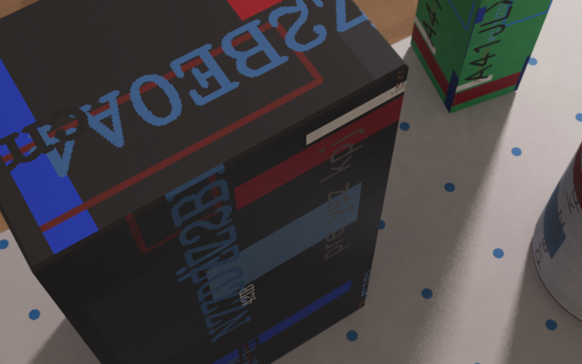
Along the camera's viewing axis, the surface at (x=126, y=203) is 17.8 centimetres out.
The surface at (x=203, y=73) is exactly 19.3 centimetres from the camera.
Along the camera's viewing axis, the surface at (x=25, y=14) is 20.2 centimetres out.
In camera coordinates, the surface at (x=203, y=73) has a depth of 19.3 centimetres.
